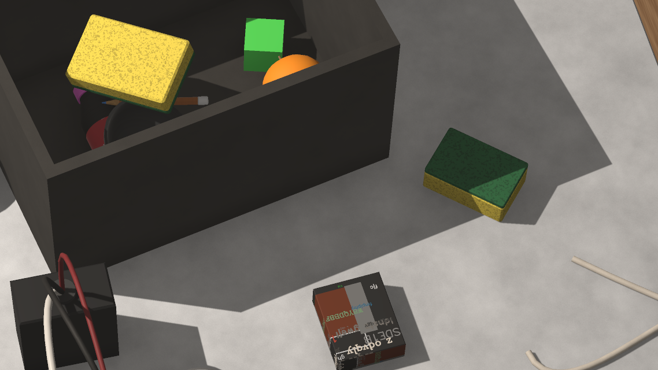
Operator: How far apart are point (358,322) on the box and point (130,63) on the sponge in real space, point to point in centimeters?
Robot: Approximately 35 cm
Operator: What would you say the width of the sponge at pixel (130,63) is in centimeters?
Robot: Approximately 8 cm
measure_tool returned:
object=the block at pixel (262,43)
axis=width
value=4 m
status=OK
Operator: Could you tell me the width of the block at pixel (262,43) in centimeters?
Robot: I think there's been a mix-up: it looks like 4 cm, not 4 m.
